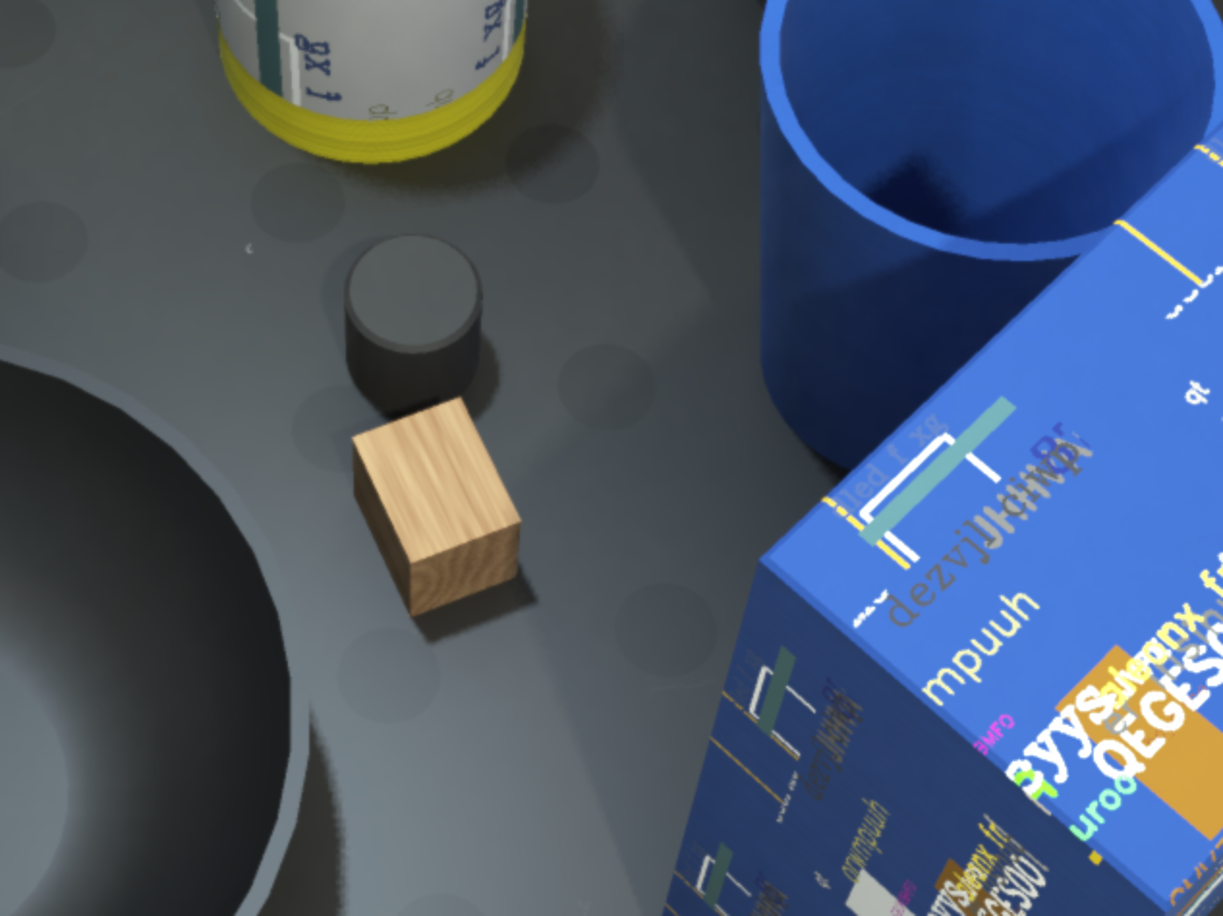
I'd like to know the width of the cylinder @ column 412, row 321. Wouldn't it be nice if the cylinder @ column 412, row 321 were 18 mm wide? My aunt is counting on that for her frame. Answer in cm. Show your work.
Distance ≈ 50.7 cm
Opposite edges: (344, 323), (480, 323)
Size in the image = 480 − 344 = 136 px
Focal length ≈ 2810 px
Real size = distance × size in the image / focal length = 50.7 × 136 / 2810 = 2.5 cm
